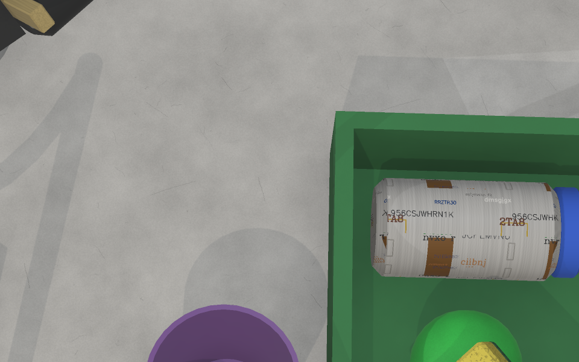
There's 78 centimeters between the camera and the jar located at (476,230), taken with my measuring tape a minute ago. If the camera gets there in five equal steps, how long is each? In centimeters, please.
15.6 centimeters

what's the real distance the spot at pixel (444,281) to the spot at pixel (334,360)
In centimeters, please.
12.2 centimeters

